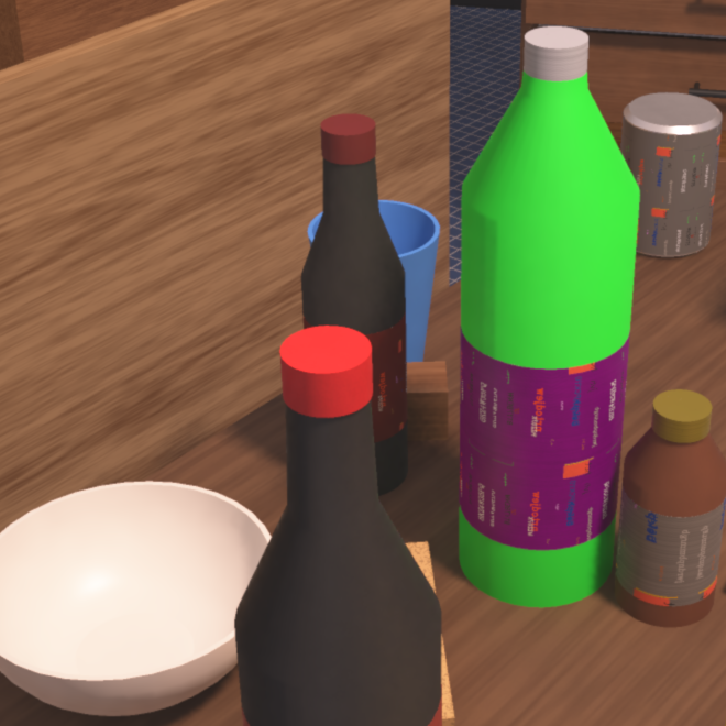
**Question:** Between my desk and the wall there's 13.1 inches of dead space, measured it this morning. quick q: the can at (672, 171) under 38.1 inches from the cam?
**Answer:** Nope

